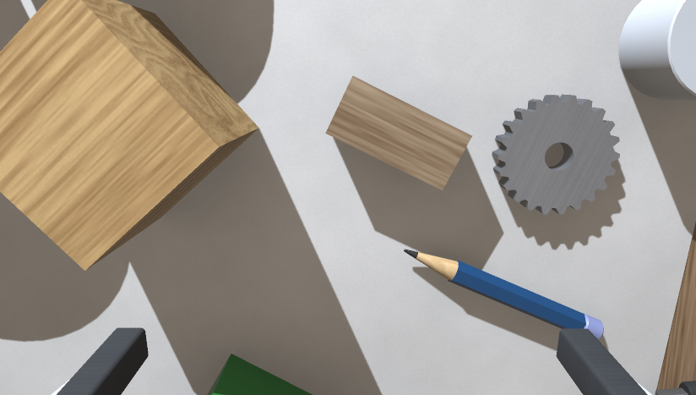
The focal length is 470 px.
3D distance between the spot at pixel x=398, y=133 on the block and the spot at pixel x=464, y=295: 8 centimetres
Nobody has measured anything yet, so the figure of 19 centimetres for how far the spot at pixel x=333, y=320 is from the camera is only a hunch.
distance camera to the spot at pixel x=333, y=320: 21 centimetres
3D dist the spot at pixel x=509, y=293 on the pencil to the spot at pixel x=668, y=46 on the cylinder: 10 centimetres
